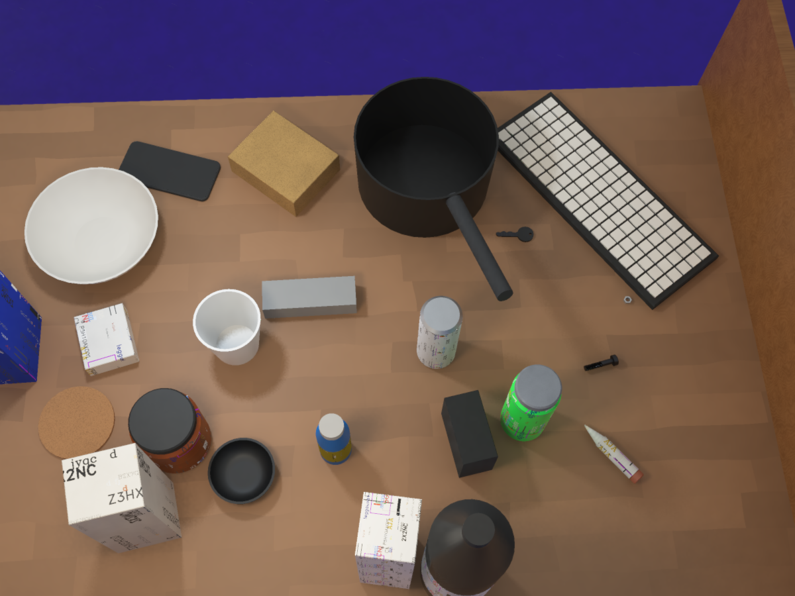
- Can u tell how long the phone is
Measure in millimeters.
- around 143 mm
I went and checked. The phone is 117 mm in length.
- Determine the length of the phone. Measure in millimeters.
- 117 mm
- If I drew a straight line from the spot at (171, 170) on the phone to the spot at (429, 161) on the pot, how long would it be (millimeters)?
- around 314 mm
